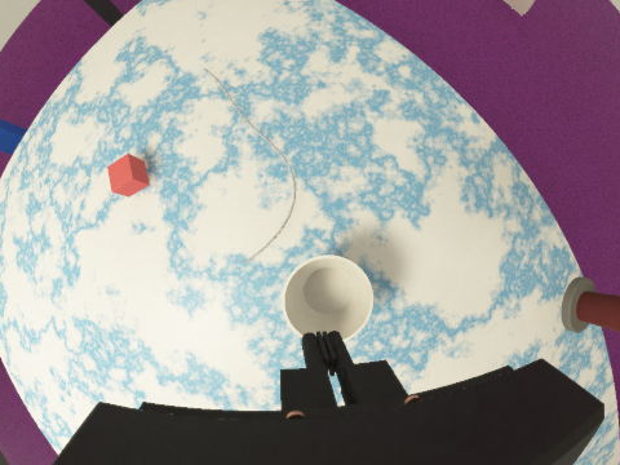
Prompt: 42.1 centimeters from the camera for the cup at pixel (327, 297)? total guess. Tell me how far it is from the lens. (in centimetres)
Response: Roughly 34 centimeters

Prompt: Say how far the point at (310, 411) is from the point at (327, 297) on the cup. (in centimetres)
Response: Roughly 27.4 centimeters

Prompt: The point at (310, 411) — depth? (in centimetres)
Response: Roughly 6.9 centimeters

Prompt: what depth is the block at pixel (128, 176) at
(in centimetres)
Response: Roughly 32.4 centimeters

